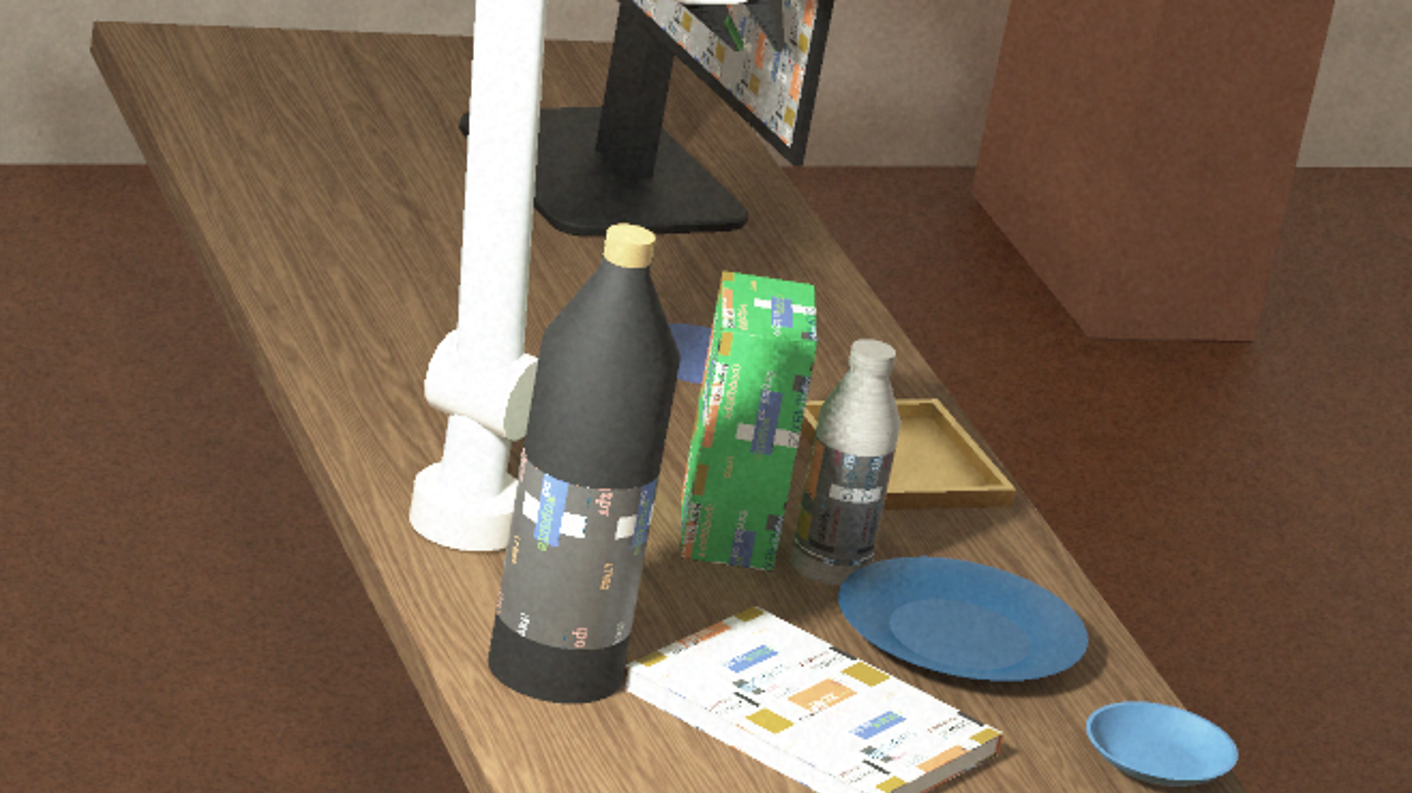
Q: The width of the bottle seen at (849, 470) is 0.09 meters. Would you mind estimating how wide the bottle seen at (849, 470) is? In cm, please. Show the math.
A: Physical size ≈ 9.0 cm, as given
Answer: 9.0 cm
